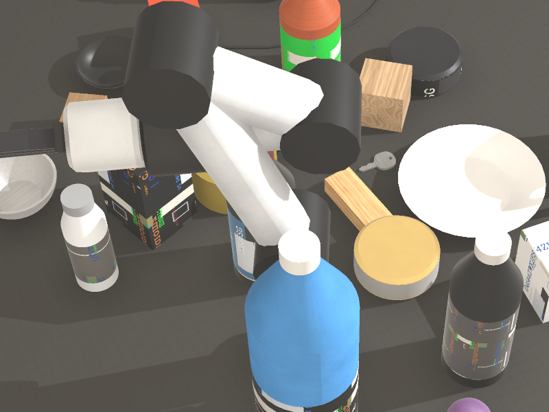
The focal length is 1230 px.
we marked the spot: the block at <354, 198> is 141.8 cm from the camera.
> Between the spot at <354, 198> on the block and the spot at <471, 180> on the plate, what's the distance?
14.6 cm
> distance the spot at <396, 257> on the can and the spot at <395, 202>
11.5 cm
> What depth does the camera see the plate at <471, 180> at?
145 cm
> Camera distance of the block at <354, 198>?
141.8 cm
